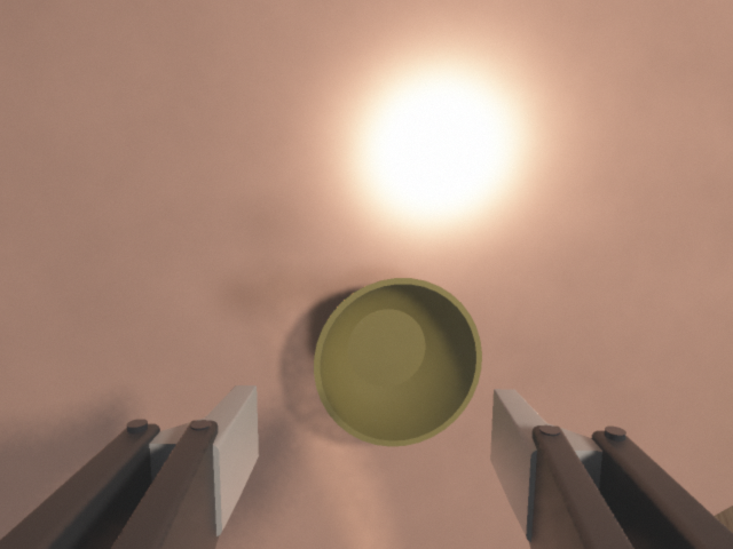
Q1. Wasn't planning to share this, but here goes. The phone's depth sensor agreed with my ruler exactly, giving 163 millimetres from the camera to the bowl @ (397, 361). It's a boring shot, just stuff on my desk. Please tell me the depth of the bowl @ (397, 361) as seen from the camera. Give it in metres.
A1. 0.163 meters

